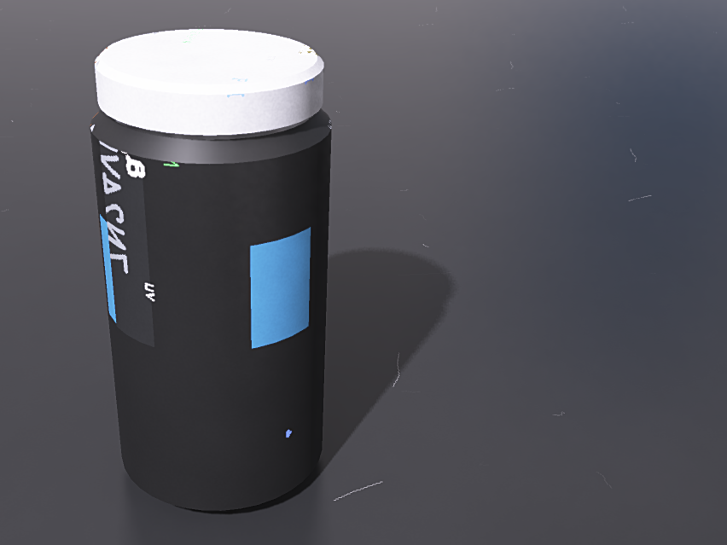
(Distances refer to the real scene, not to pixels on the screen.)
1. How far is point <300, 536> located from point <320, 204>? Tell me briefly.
That's roughly 10.9 centimetres.
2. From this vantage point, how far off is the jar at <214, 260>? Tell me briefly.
I'd say 25.9 centimetres.
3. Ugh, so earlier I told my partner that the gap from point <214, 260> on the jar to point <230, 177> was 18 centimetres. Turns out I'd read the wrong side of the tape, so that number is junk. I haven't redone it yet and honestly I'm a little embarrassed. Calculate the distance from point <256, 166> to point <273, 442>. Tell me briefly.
They're about 9.5 centimetres apart.
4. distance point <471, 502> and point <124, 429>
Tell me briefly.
roughly 12 centimetres
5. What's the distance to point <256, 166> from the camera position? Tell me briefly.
25 centimetres.
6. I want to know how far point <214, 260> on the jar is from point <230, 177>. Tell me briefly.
2.5 centimetres
